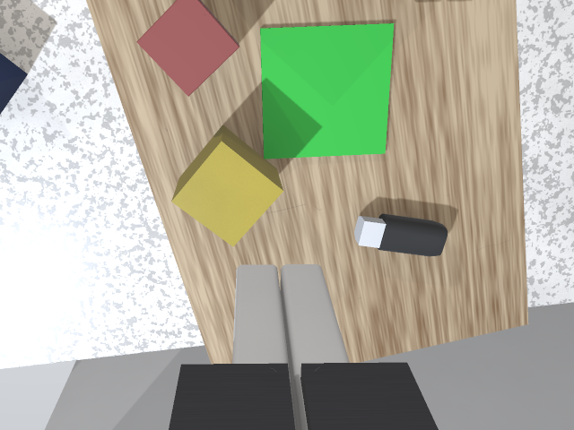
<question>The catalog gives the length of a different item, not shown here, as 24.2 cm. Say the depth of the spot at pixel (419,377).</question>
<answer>Relative to the camera, the spot at pixel (419,377) sits at a depth of 63.9 cm.</answer>
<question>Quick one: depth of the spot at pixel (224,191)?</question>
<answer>The range from the camera to the spot at pixel (224,191) is 25 cm.</answer>
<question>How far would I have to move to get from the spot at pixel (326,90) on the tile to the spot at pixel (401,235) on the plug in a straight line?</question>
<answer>The Euclidean distance from the spot at pixel (326,90) on the tile to the spot at pixel (401,235) on the plug measures 9.6 cm.</answer>
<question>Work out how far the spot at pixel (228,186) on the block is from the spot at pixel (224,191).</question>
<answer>In the real scene, the spot at pixel (228,186) on the block and the spot at pixel (224,191) are separated by 0.3 cm, point to point.</answer>
